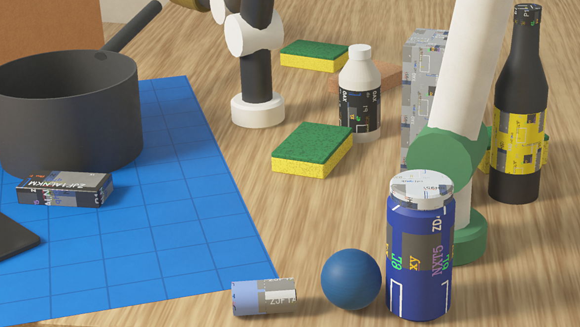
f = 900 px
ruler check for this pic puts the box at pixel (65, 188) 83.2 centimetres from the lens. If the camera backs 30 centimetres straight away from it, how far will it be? It works out to 113.2 centimetres.
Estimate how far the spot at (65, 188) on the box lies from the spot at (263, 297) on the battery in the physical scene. I get 26.7 centimetres.
